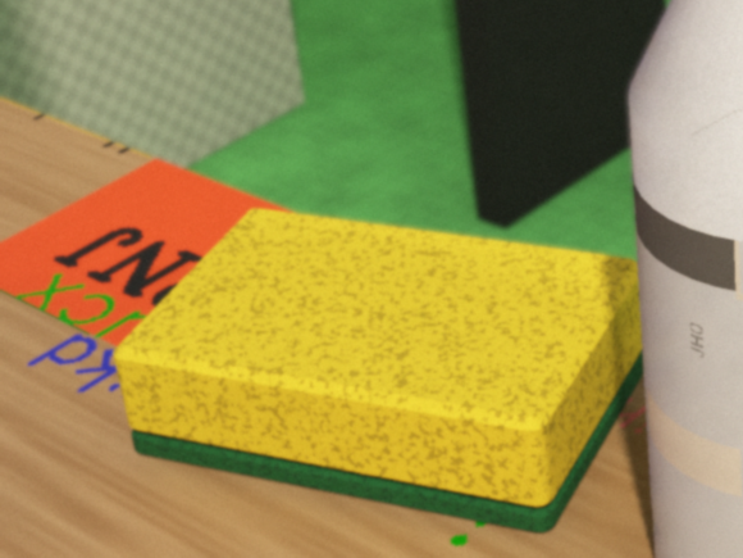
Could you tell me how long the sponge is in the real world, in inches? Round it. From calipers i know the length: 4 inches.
4
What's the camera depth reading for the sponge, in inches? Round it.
15
